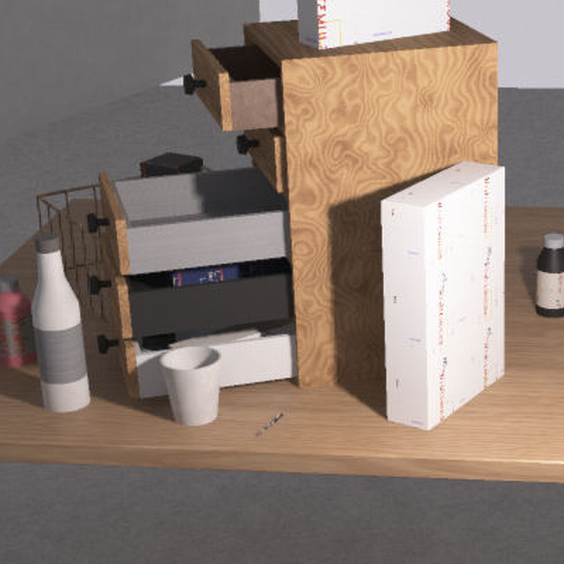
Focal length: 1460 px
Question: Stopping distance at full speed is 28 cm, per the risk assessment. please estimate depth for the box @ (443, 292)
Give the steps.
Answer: Real span ≈ 31.4 cm
Edges: (442, 171), (442, 419)
Span in pixels = 419 − 171 = 248 px
Depth = focal length × real span / span in pixels = 1460 × 31.4 / 248 = 184.9 cm
